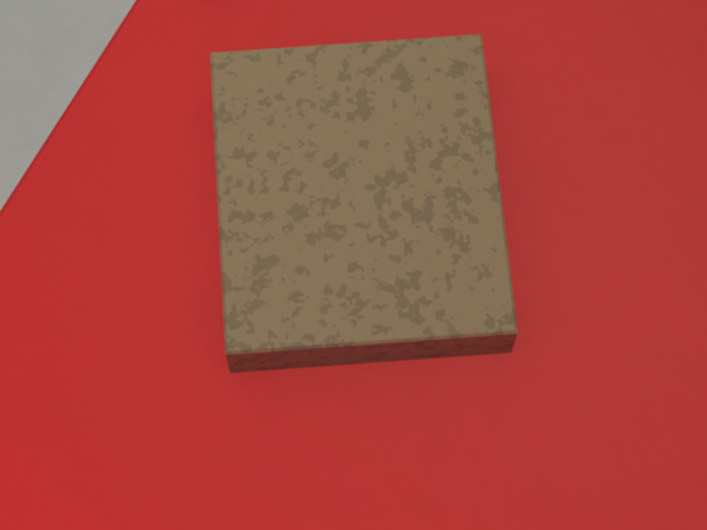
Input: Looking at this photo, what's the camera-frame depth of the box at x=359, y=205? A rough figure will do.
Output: about 0.47 meters
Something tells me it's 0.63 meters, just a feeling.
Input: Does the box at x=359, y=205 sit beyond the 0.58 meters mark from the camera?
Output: no
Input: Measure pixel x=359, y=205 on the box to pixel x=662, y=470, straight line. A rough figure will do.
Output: about 0.12 meters
